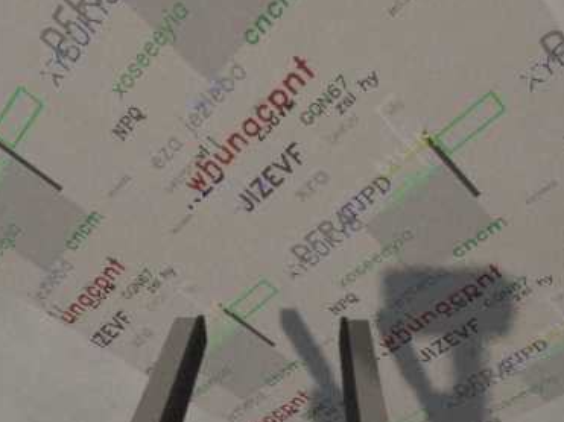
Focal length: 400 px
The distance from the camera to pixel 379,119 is 127mm.
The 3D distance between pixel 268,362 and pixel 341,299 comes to 48mm.
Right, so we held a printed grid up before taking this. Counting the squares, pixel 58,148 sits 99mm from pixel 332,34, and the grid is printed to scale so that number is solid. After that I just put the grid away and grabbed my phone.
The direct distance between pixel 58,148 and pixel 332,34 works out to 99mm.
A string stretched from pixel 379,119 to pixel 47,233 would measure 130mm.
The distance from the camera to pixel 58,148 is 142mm.
